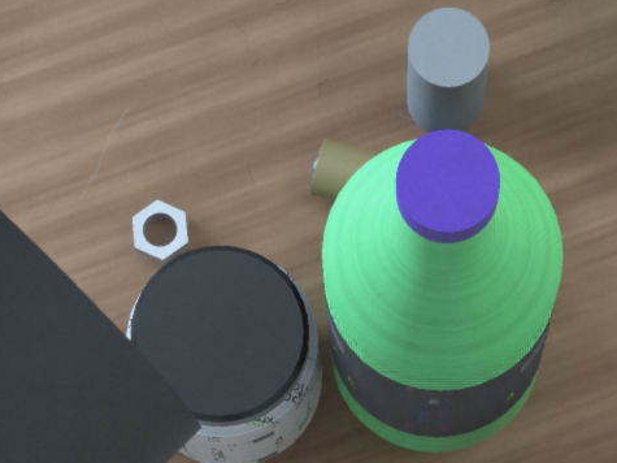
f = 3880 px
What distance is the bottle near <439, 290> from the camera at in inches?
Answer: 46.3
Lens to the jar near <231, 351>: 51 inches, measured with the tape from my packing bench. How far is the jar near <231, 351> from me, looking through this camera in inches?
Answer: 51
